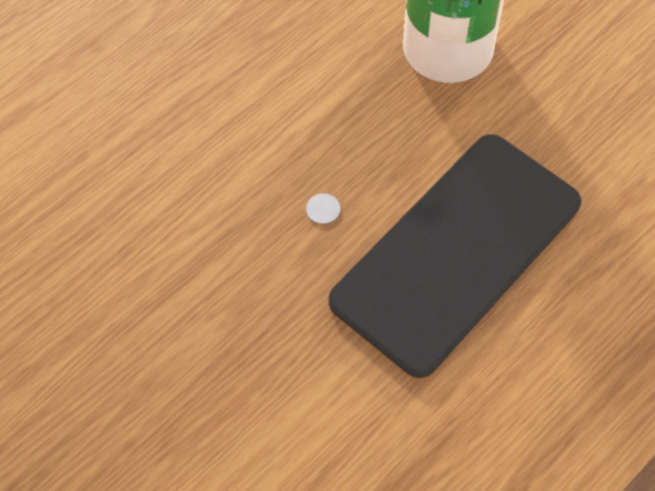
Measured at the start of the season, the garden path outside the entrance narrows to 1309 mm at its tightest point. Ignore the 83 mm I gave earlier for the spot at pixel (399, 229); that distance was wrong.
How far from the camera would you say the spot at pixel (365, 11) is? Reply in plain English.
726 mm or so.

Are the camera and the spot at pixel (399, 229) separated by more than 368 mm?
Yes.

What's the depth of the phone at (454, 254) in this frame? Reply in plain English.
Roughly 633 mm.

